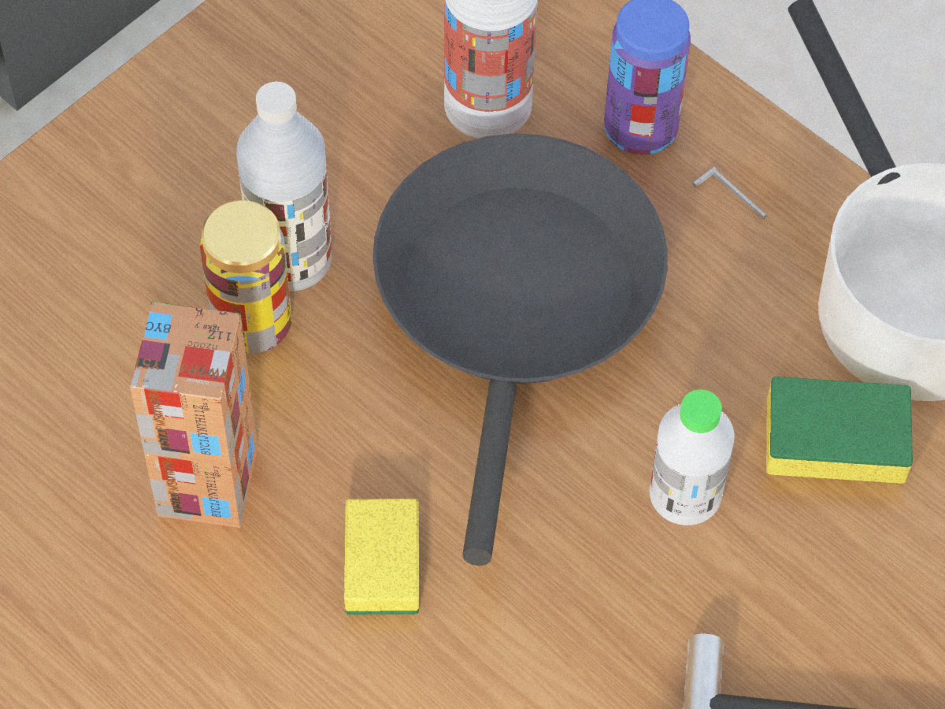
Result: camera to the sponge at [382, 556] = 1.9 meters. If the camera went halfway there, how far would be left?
That would be 0.95 meters.
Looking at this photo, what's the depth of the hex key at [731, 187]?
It's 2.11 meters away.
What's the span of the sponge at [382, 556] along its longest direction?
It's 0.09 meters long.
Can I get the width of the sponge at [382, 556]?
0.06 meters wide.
